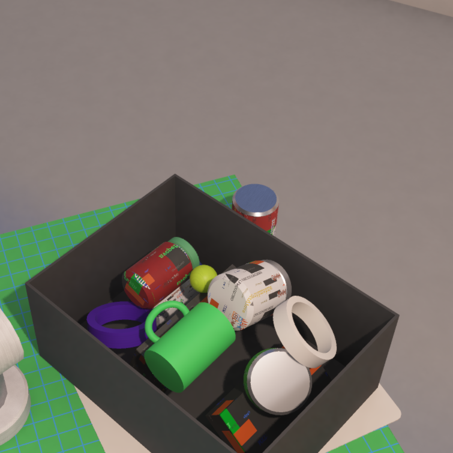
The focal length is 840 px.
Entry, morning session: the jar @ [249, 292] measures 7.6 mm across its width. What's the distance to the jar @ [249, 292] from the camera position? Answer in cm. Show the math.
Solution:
7.6 mm can't be right, so I'll go by the picture.
Real size ≈ 7.6 cm
Opposite edges: (237, 267), (262, 319)
Size in pixels = √((262 − 237)² + (319 − 267)²) = 58 px
Distance = focal length × real size ÷ size in pixels = 840 × 7.6 ÷ 58 = 110.1 cm
